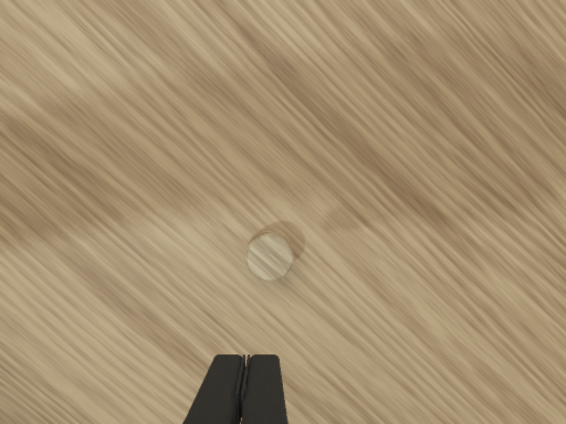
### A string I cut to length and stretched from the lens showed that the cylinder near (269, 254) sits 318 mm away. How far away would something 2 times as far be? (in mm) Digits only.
636

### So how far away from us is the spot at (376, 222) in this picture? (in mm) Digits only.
359

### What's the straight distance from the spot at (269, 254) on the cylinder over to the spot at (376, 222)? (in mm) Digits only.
112

